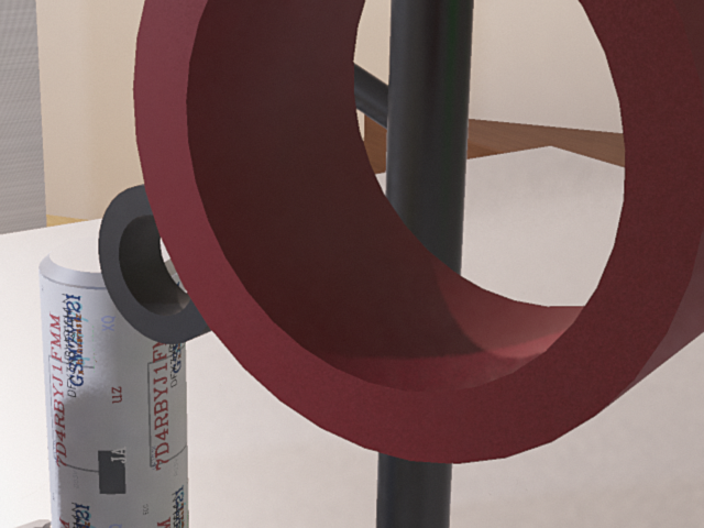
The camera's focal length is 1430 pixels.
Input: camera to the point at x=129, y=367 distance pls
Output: Somewhere near 20.2 inches.
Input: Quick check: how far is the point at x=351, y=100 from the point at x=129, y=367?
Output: It comes to 10.5 inches.
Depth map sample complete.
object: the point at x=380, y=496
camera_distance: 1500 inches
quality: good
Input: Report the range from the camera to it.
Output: I think there's been a mix-up: it looks like 15.6 inches, not 1500 inches.
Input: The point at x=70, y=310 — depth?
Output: About 19.9 inches.
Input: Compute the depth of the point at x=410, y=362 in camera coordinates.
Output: The depth is 9.1 inches.
